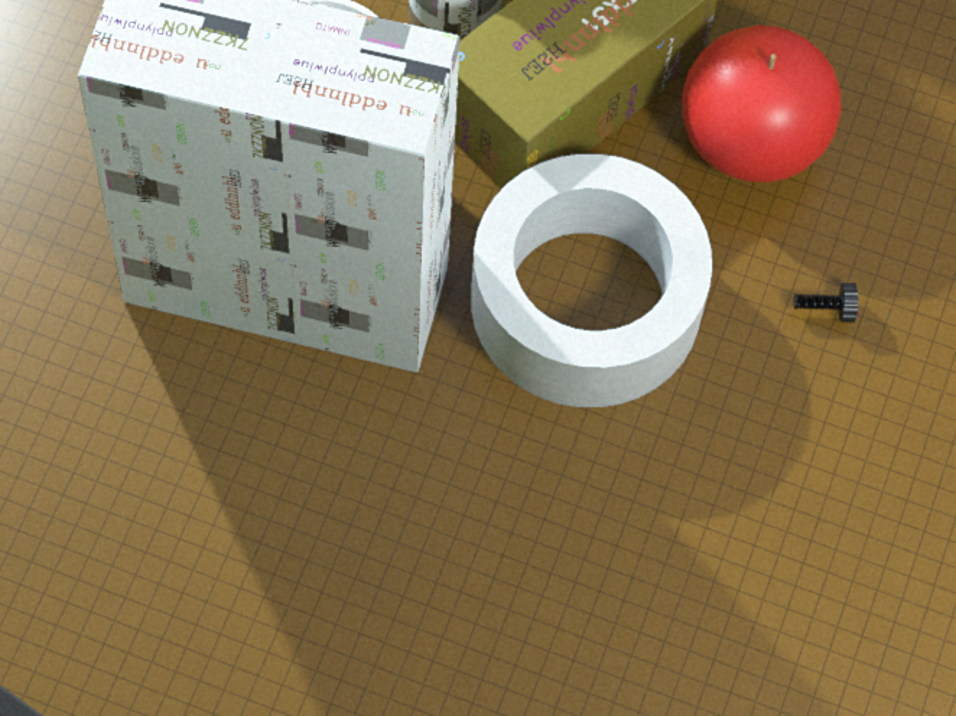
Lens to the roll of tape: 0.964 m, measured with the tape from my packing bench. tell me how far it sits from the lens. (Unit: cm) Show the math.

Distance from the camera = 96.4 cm (from the question)
So the depth is 96.4 cm.
